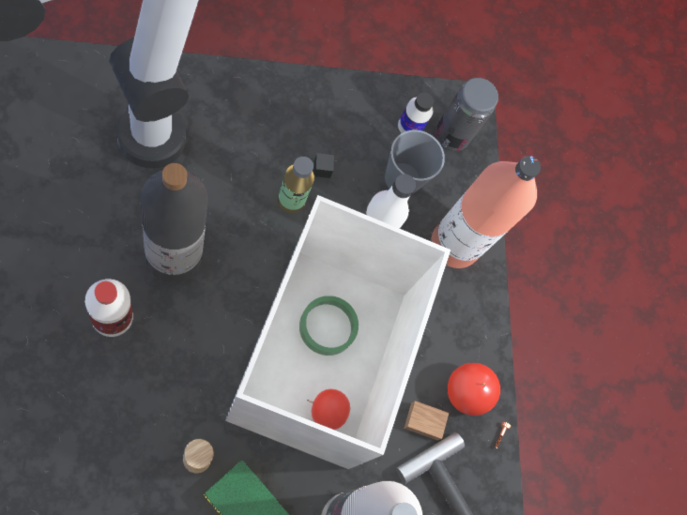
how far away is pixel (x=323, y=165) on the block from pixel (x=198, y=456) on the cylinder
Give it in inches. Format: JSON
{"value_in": 20.3}
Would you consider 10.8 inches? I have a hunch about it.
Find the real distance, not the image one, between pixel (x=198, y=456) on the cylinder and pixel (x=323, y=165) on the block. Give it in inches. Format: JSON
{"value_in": 20.3}
